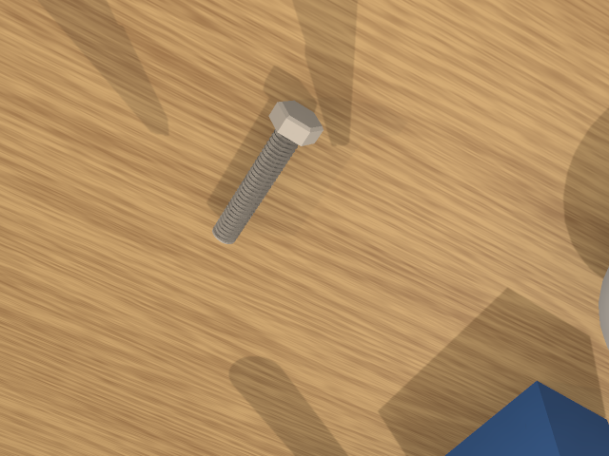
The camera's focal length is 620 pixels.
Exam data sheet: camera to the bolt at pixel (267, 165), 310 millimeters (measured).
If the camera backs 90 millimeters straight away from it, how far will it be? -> That would be 400 millimeters.
